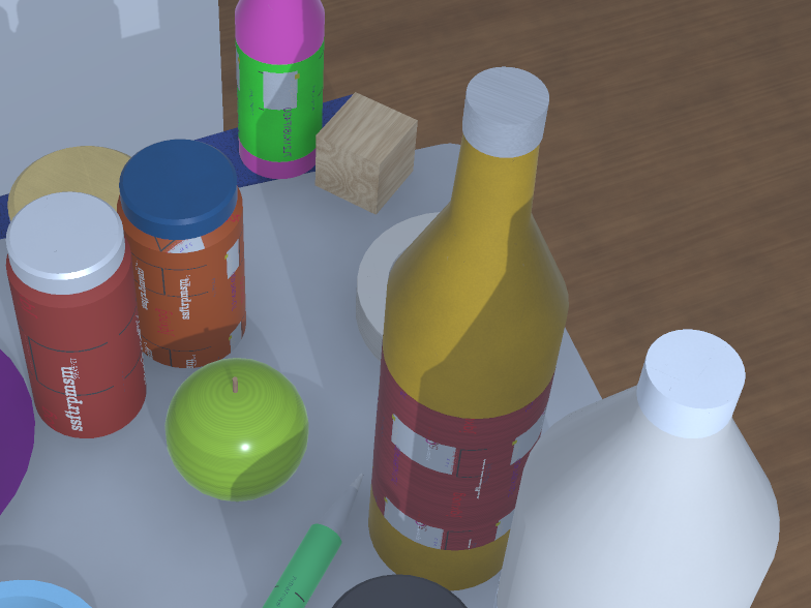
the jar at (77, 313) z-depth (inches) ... 29.4
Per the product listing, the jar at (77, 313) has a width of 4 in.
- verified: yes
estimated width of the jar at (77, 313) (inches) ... 4
